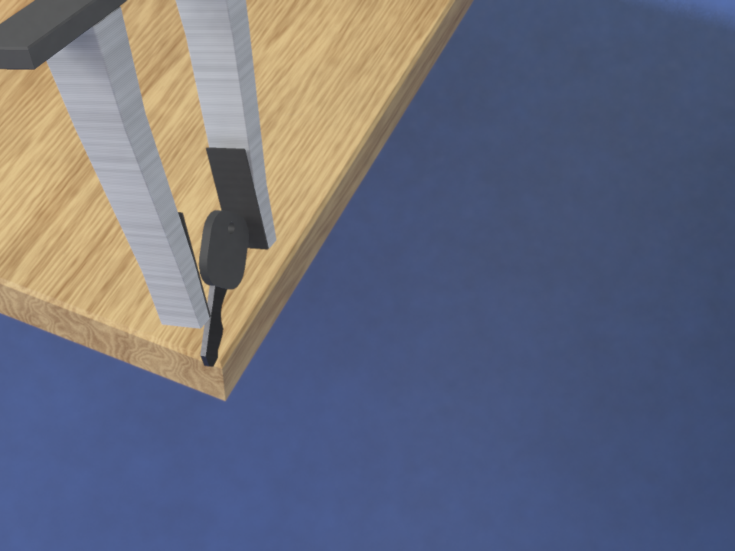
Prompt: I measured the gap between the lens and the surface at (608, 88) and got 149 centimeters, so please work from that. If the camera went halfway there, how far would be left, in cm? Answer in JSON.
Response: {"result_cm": 74.5}

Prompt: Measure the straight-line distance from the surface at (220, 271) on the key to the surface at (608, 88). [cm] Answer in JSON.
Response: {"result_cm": 116.8}

